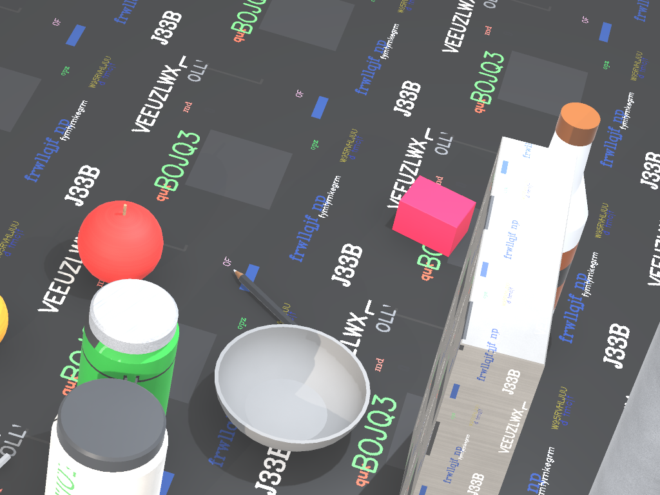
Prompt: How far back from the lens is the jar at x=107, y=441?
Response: 1300mm

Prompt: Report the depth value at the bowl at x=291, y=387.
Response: 1529mm

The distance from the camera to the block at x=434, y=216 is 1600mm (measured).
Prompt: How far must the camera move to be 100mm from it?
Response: 1500mm

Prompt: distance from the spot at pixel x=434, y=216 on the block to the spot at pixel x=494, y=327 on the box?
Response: 458mm

